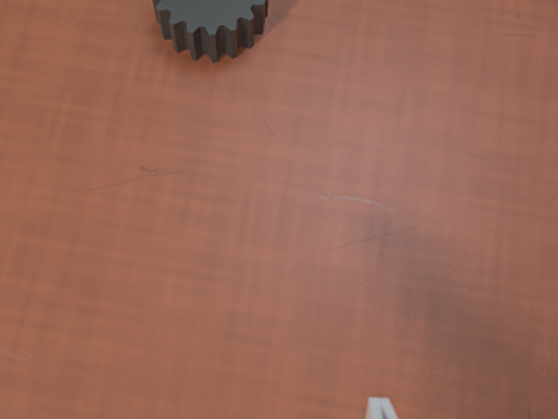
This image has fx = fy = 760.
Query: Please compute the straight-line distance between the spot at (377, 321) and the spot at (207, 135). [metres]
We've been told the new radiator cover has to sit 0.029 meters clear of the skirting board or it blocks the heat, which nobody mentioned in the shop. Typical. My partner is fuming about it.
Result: 0.087 meters
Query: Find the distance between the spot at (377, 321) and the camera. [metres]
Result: 0.251 meters
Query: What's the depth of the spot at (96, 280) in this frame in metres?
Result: 0.252 meters
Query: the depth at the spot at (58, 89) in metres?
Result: 0.273 meters
